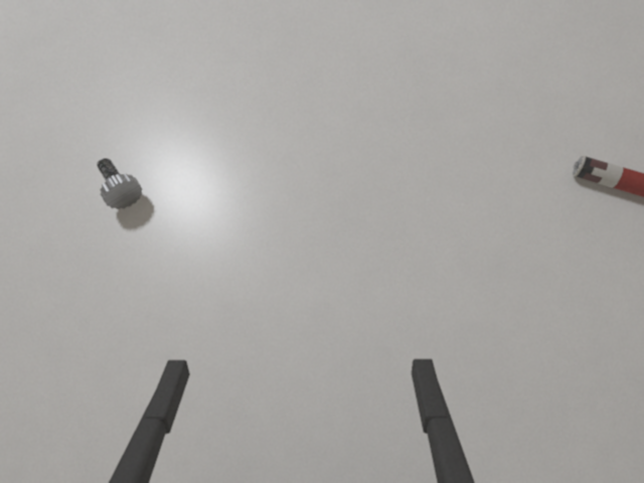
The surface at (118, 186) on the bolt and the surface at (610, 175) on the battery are 23.6cm apart.
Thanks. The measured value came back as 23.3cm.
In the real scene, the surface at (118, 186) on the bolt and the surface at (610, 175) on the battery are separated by 23.3cm, point to point.
